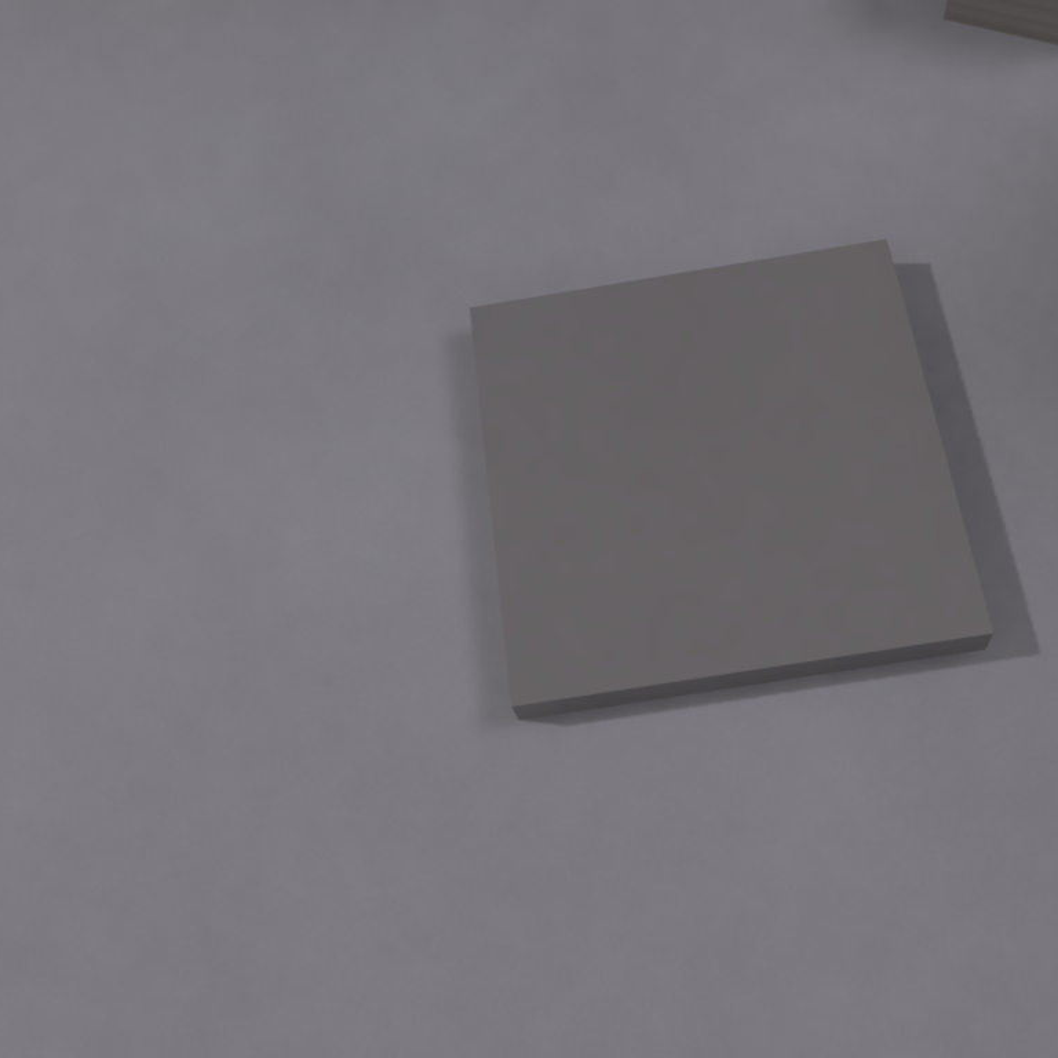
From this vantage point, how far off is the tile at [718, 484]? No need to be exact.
9 inches
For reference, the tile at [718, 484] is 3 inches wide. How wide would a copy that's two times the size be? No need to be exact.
6 inches
